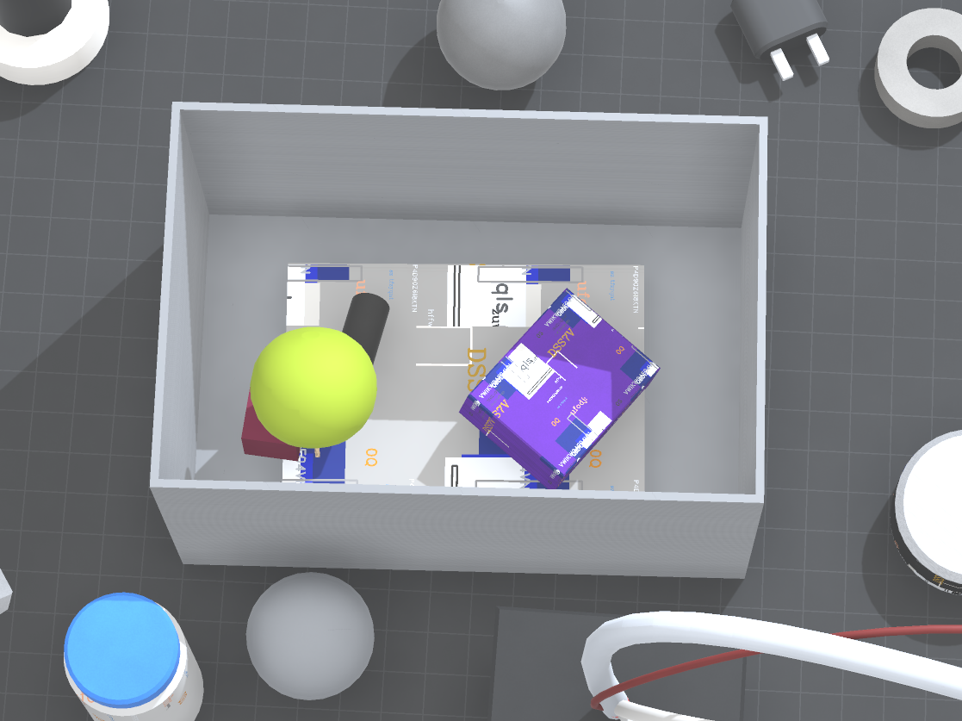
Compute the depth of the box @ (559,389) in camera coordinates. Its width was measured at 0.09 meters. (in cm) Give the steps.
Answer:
Physical size = 9.0 cm (as stated)
Edges: (504, 451), (613, 328)
Size in pixels = √((613 - 504)² + (451 - 328)²) = 164 px
Focal length ≈ 3550 px
Depth = focal length × physical size / size in pixels = 3550 × 9.0 / 164 = 194.8 cm
